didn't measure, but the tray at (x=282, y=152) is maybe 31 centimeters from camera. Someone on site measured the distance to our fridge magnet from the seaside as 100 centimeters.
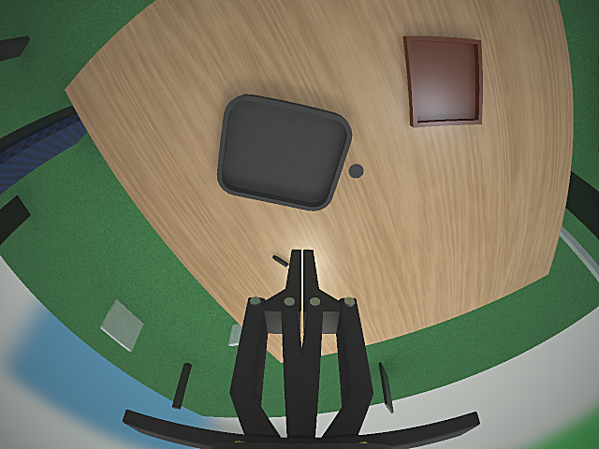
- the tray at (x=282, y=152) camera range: 42 centimeters
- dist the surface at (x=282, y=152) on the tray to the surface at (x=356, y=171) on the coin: 13 centimeters
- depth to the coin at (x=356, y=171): 44 centimeters
